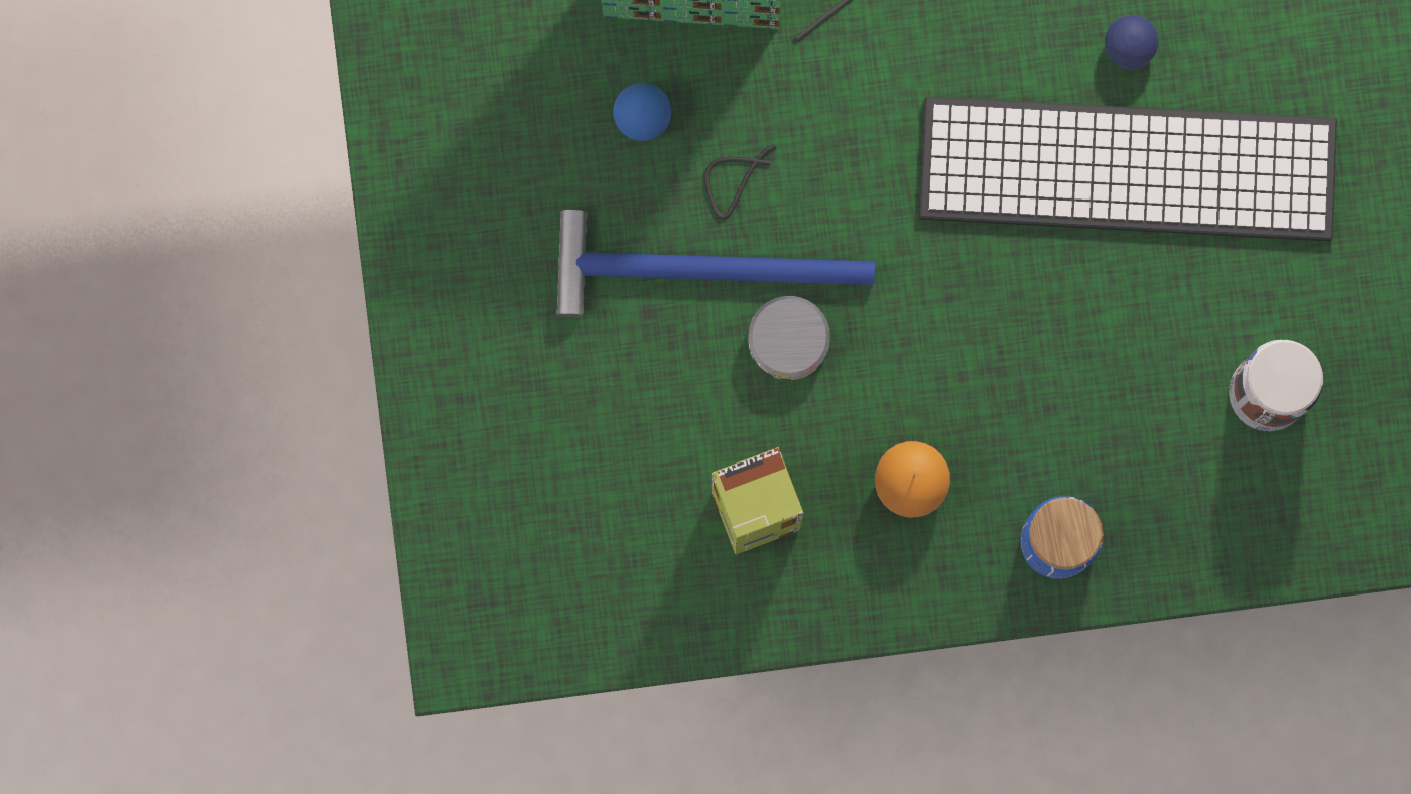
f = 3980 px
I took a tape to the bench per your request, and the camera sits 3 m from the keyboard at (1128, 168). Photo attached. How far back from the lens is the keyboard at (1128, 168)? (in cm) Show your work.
Distance = 300.0 cm (as stated)
No estimate is needed, so the answer is 300.0 cm.
